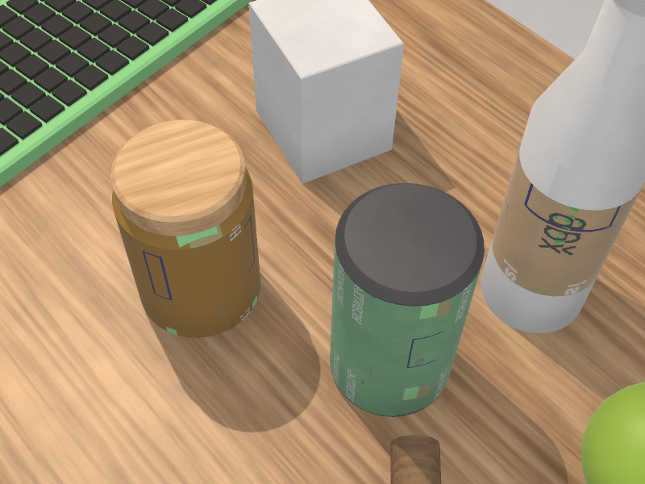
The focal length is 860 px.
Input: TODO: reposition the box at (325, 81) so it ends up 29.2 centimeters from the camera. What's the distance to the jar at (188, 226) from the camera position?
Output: 40 centimeters
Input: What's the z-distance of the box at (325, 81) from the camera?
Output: 48.7 centimeters
